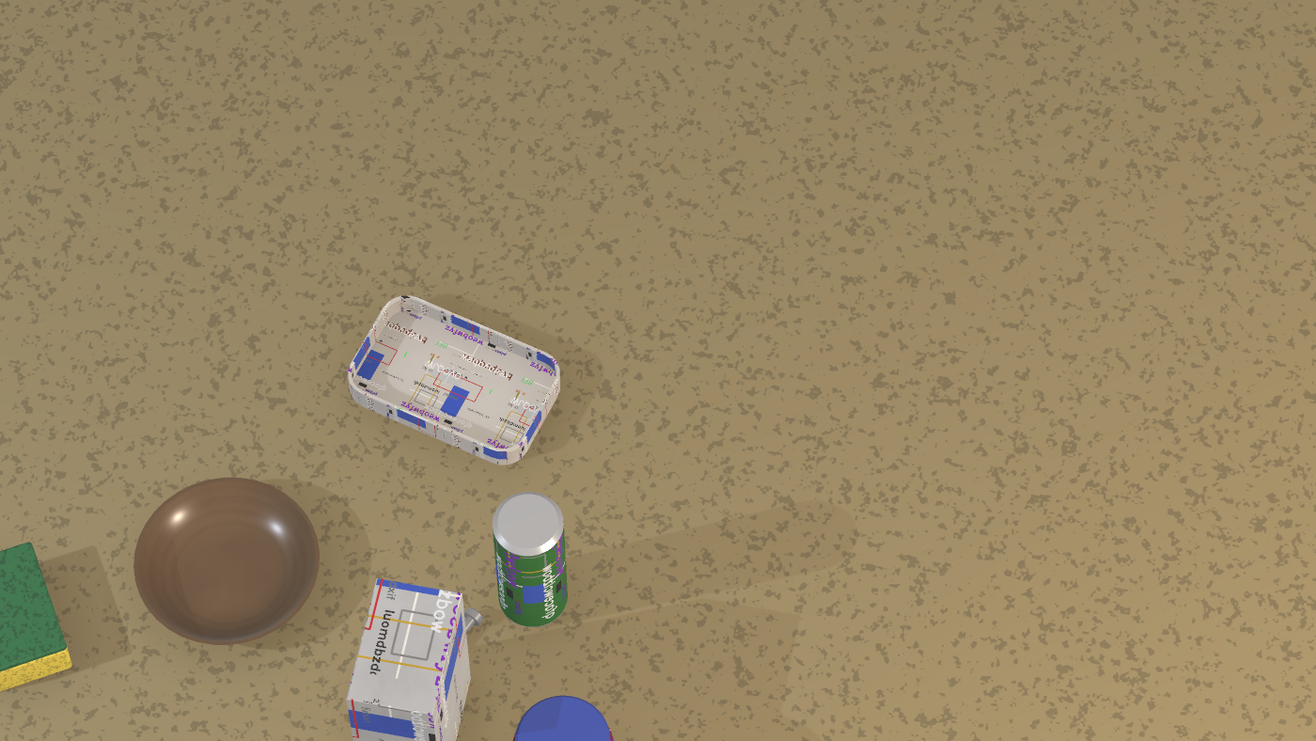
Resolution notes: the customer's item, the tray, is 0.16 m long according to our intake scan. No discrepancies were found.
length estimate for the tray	0.16 m.
